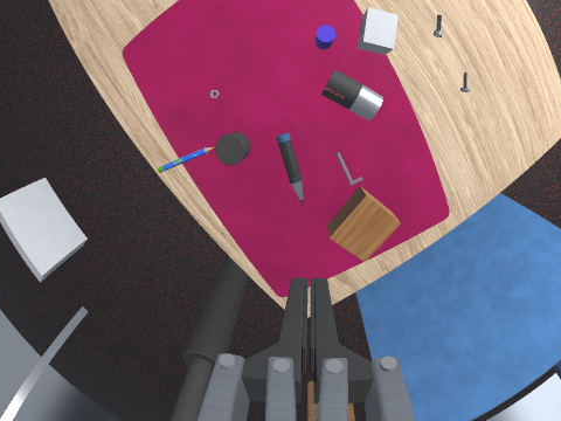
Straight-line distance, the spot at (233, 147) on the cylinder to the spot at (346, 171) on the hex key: 14 cm.
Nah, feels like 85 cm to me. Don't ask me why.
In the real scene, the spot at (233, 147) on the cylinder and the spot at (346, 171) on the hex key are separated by 14 cm, point to point.
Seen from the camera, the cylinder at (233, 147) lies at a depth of 28 cm.
